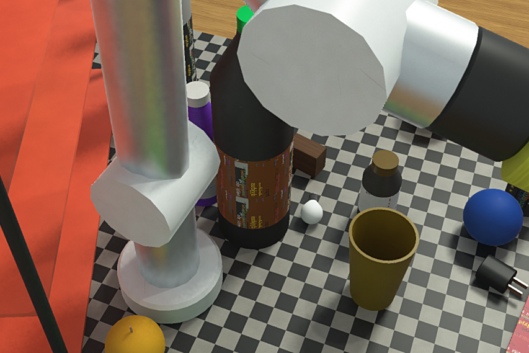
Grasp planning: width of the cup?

6.5 centimeters

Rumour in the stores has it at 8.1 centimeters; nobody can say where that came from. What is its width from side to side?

6.5 centimeters

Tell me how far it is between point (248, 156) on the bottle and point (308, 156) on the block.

19 centimeters

